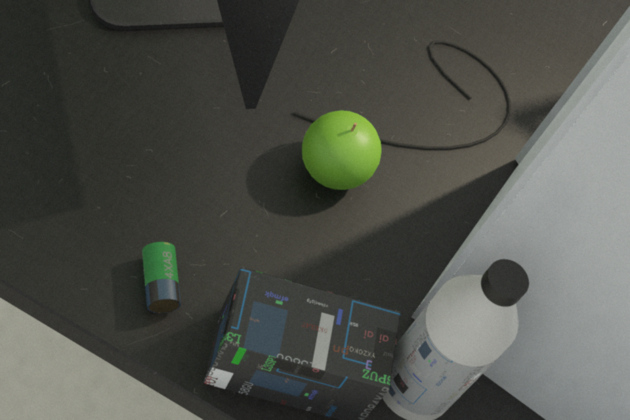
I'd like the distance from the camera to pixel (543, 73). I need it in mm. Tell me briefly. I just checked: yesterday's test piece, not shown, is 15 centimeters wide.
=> Its depth is about 1218 mm.
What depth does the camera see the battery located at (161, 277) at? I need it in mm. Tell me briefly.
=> That's 972 mm.
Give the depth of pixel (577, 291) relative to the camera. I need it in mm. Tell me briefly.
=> About 897 mm.
